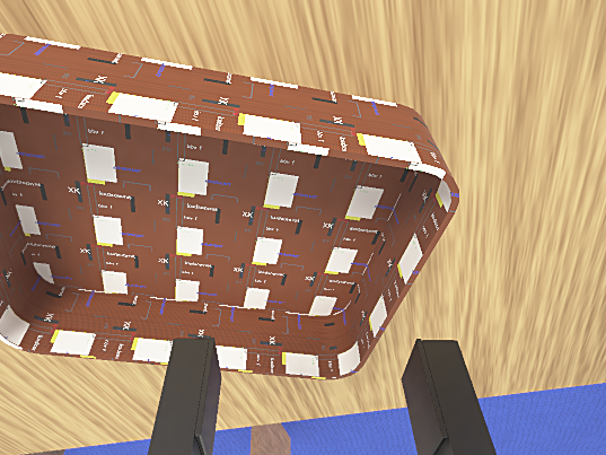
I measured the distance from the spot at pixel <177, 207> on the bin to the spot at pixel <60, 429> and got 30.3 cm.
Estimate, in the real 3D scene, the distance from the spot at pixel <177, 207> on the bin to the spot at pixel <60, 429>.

30.3 cm.

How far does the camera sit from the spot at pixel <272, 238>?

About 22.2 cm.

